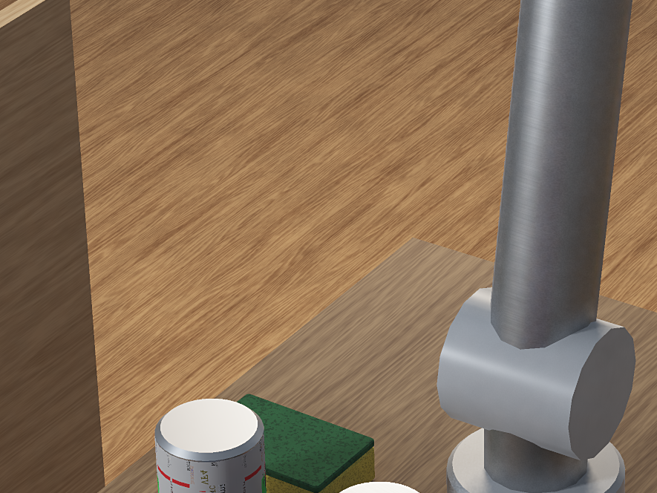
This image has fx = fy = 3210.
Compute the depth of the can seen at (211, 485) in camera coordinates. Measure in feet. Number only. 7.1
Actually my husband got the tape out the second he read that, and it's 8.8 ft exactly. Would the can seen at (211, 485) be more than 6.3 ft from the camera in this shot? Yes.
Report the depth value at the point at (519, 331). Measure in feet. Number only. 8.9
